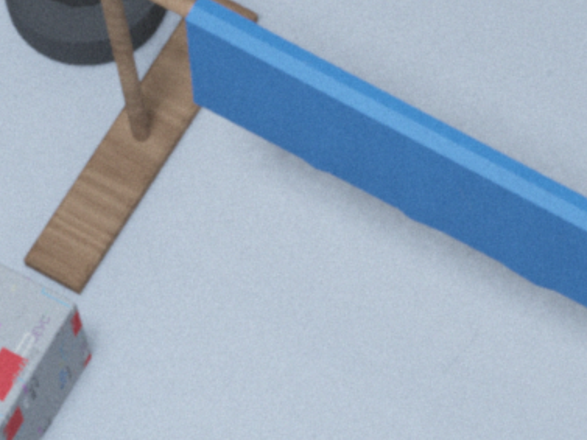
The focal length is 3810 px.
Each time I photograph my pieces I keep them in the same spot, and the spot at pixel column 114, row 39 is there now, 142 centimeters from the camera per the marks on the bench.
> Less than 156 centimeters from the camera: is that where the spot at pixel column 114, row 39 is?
Yes
